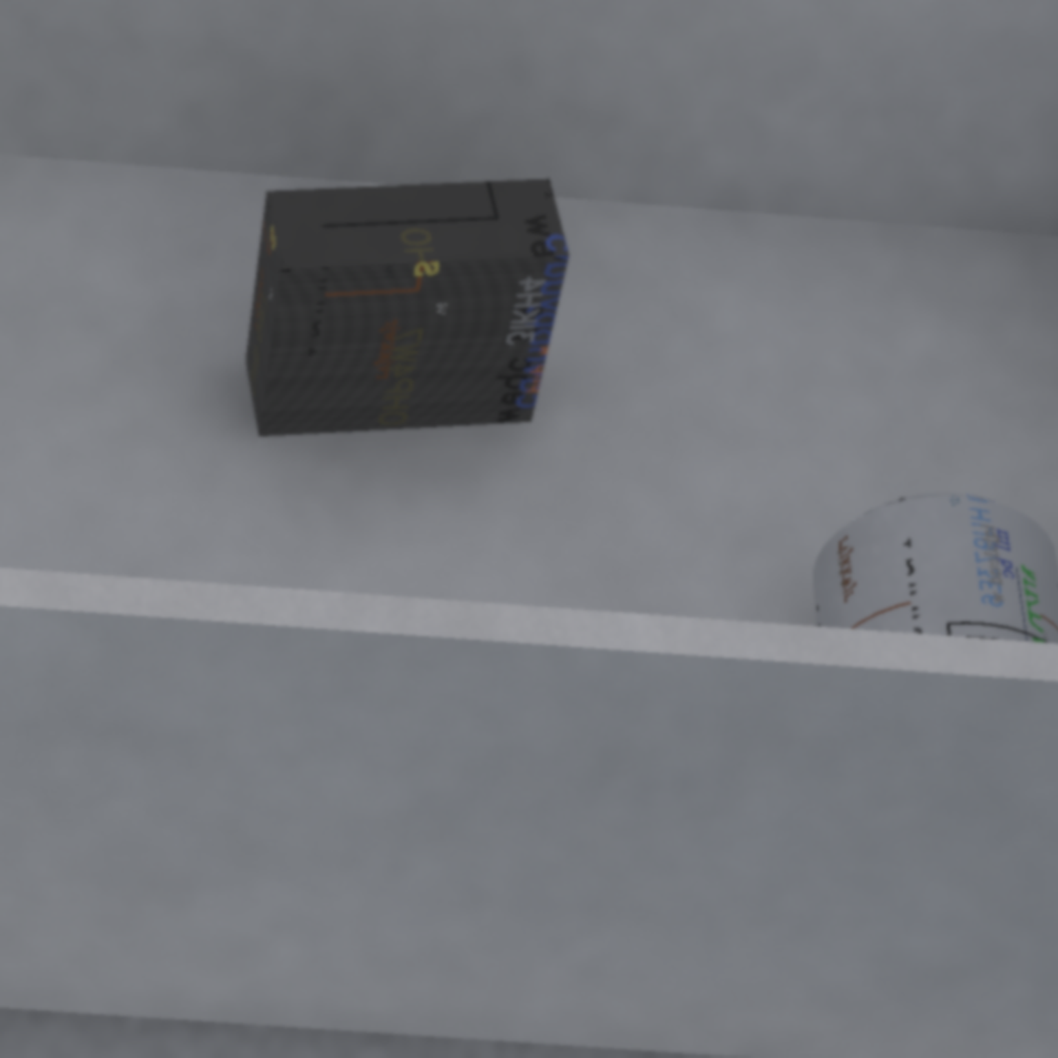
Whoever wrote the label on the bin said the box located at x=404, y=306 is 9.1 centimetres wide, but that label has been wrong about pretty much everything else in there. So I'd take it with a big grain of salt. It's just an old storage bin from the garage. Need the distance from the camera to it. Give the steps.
True size ≈ 8.5 cm
Edge pixels: (250, 314), (557, 300)
Size in the image = √((557 − 250)² + (314 − 300)²) = 307 px
Focal length ≈ 3420 px
Depth = focal length × true size / size in the image = 3420 × 8.5 / 307 = 94.7 cm
